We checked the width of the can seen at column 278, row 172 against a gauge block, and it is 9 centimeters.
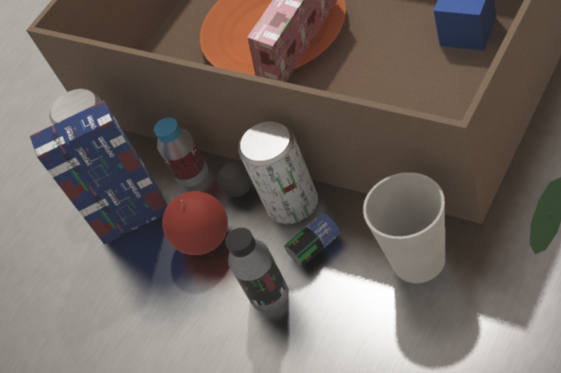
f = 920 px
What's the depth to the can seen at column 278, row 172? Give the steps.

Actual size = 9.0 cm, as given
Opposite edges: (253, 184), (304, 161)
Size in the image = sqrt((304 - 253)^2 + (184 - 161)^2) = 56 px
Depth = focal length * actual size / size in the image = 920 * 9.0 / 56 = 147.9 cm
